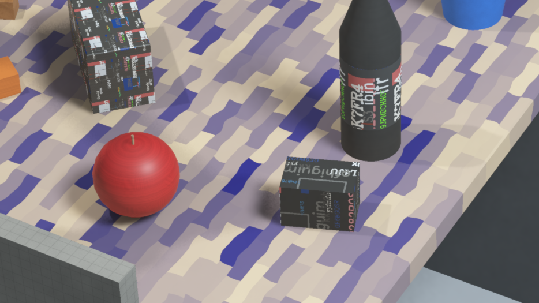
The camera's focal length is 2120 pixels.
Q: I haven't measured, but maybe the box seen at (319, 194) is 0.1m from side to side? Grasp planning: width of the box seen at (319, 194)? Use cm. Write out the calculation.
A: Distance ≈ 200.1 cm
Endpoints: (279, 190), (359, 197)
Apparent size = √((359 - 279)² + (197 - 190)²) = 80 px
Actual size = distance × apparent size / focal length = 200.1 × 80 / 2120 = 7.6 cm
